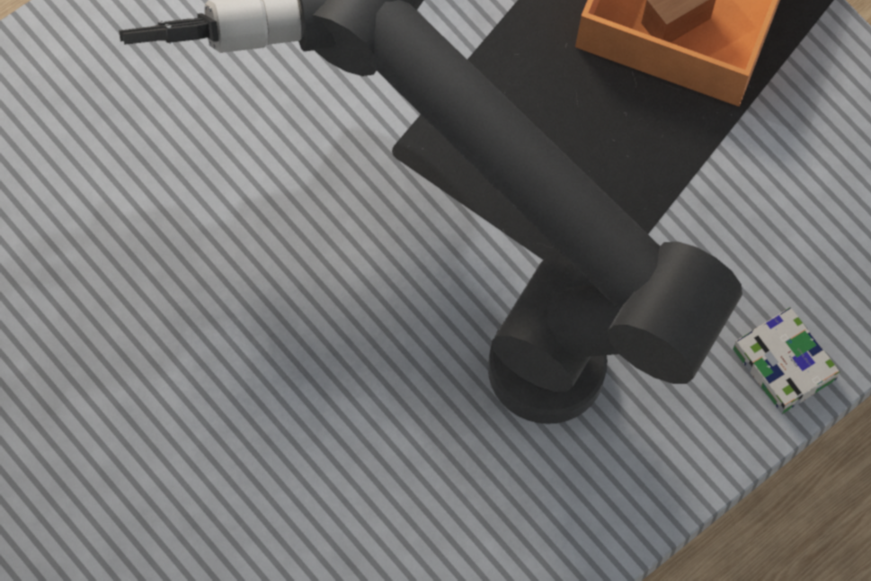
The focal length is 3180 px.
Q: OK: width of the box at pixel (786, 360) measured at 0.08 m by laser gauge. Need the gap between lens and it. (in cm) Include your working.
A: Physical size = 8.0 cm (given)
Endpoints: (757, 382), (814, 338)
Size in pixels = √((814 - 757)² + (382 - 338)²) = 72 px
Distance = focal length · physical size / size in pixels = 3180 · 8.0 / 72 = 353.3 cm
